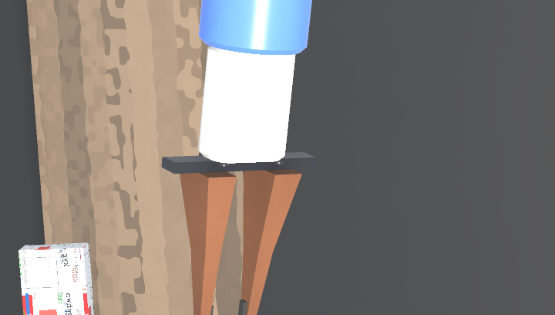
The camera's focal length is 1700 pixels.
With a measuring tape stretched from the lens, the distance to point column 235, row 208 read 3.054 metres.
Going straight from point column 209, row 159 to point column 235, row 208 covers 2.392 metres.
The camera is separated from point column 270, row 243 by 0.684 metres.
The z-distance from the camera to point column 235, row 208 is 3.054 metres.
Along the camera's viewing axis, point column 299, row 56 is 0.757 metres out.
